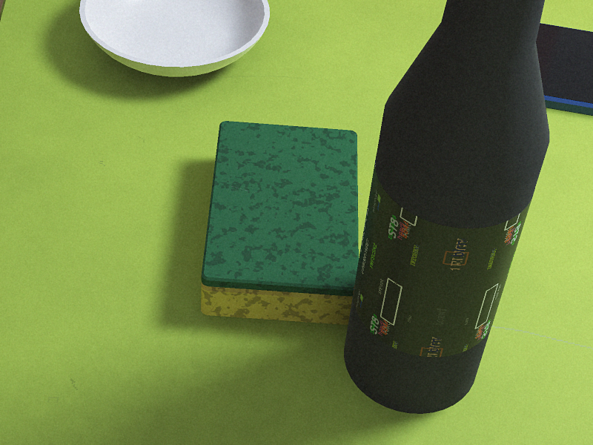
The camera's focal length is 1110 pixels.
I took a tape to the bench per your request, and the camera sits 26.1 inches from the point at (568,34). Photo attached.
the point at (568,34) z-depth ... 26.1 inches
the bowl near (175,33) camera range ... 25.3 inches
